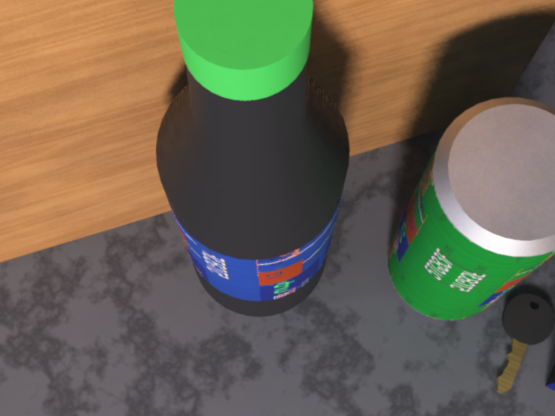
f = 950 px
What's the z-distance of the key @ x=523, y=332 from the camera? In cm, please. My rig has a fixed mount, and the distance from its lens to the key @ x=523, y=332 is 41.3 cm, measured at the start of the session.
The range from the camera to the key @ x=523, y=332 is 41.3 cm.
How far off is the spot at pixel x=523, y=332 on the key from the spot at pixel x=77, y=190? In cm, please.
A straight line from the spot at pixel x=523, y=332 on the key to the spot at pixel x=77, y=190 would be 20 cm long.
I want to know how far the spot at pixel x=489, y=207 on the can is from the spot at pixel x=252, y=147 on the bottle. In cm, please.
The Euclidean distance from the spot at pixel x=489, y=207 on the can to the spot at pixel x=252, y=147 on the bottle measures 8.8 cm.
